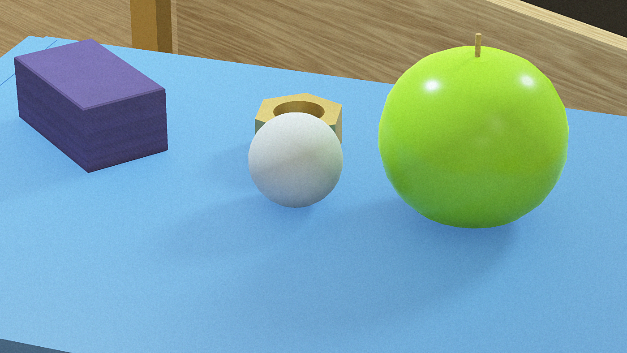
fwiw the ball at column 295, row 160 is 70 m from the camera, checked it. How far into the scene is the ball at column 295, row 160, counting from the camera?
I think there's been a mix-up: it looks like 70.3 cm, not 70 m.
